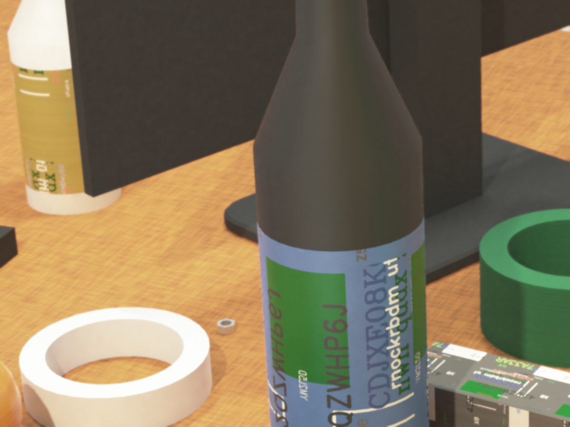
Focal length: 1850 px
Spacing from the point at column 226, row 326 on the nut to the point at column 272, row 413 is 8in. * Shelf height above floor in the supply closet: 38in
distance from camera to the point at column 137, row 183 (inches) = 52
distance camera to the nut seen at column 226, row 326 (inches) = 43
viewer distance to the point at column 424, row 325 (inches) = 35
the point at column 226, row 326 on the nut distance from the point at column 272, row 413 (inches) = 8
